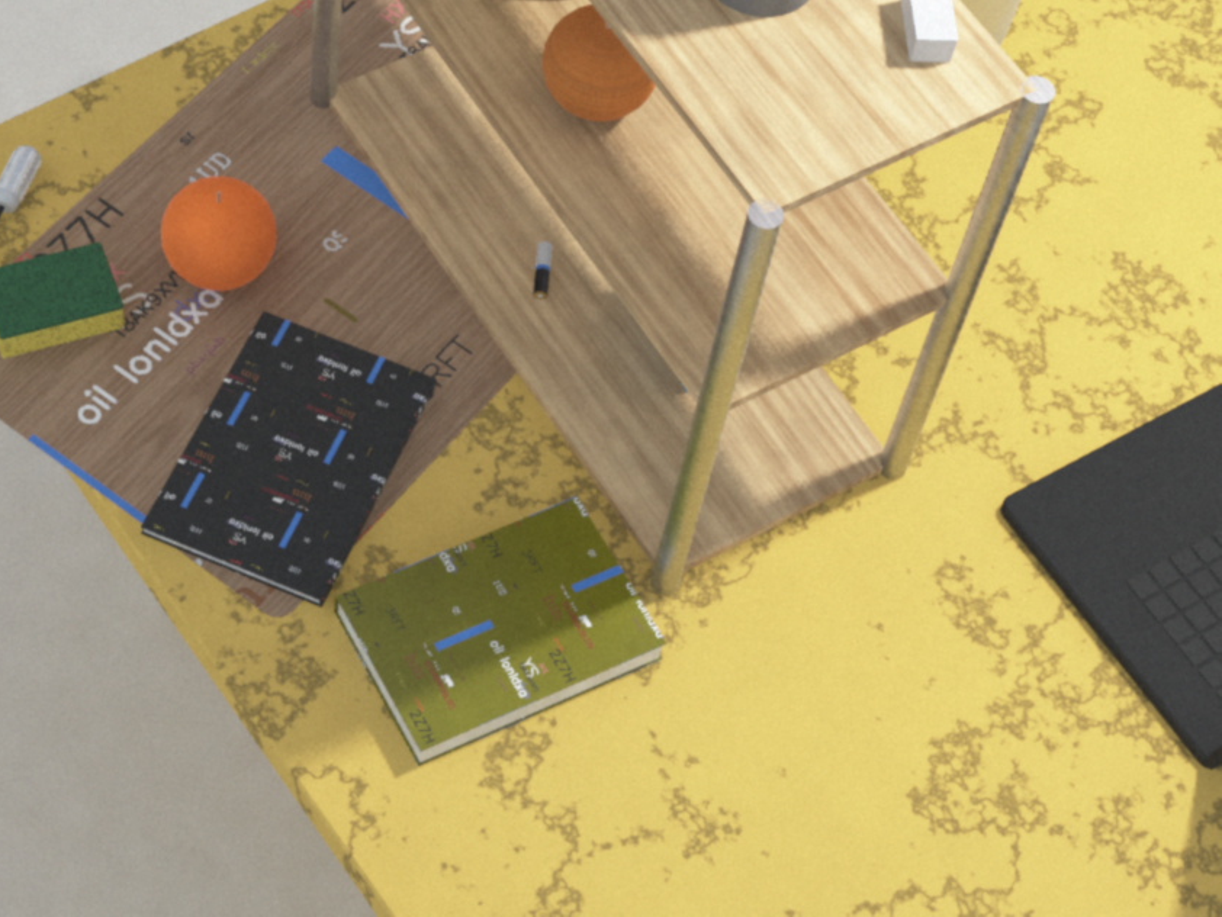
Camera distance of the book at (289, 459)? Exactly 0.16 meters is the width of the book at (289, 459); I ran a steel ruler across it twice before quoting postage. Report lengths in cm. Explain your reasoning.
True size = 16.0 cm (your figure)
Opposite edges: (205, 413), (376, 501)
Apparent size = √((376 - 205)² + (501 - 413)²) = 192 px
Focal length ≈ 2800 px
Distance from the camera = focal length · true size / apparent size = 2800 · 16.0 / 192 = 233.3 cm
